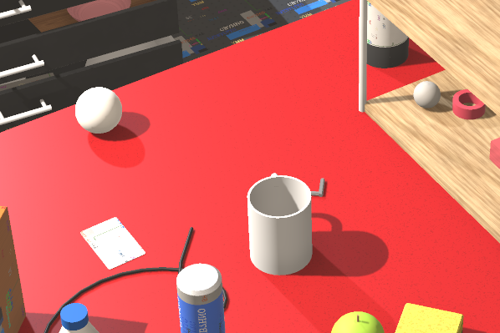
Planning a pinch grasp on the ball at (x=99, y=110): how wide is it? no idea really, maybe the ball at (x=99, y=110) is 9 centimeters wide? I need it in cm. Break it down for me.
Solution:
Depth ≈ 217.9 cm
Endpoints: (75, 110), (121, 110)
Size in pixels = 121 - 75 = 46 px
Focal length ≈ 1530 px
Real size = depth · size in pixels / focal length = 217.9 · 46 / 1530 = 6.6 cm
